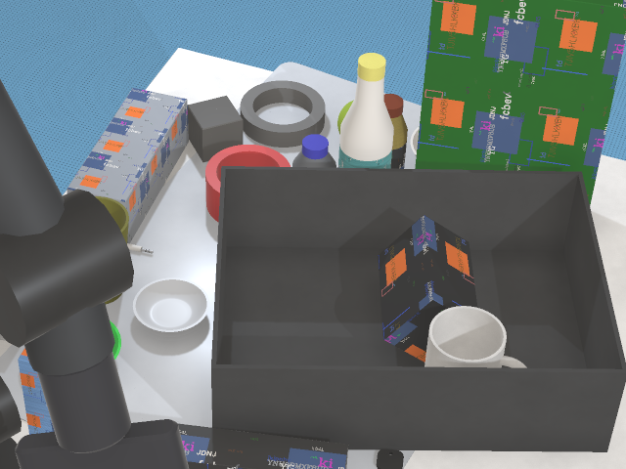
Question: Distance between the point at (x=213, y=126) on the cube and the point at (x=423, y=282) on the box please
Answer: 0.39 metres.

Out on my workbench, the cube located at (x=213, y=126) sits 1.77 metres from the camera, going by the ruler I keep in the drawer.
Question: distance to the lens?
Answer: 1.77 metres.

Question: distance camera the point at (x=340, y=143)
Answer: 1.64 metres.

